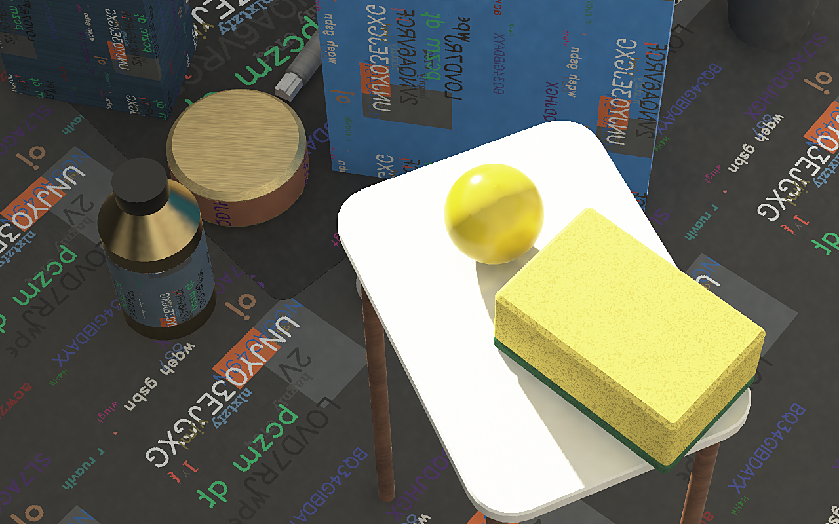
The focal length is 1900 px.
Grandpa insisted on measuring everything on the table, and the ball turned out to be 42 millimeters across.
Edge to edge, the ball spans 42 millimeters.
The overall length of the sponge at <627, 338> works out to 99 millimeters.
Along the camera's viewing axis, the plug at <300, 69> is 1205 millimeters out.
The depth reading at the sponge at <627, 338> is 751 millimeters.
